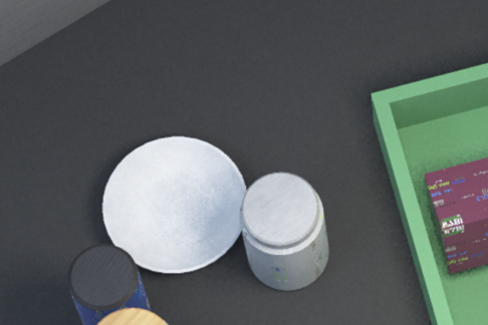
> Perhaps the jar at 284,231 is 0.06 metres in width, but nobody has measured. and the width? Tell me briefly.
0.08 metres, roughly.
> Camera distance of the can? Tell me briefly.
Roughly 2.78 metres from the viewpoint.
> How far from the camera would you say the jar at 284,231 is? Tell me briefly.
2.78 metres from the camera.
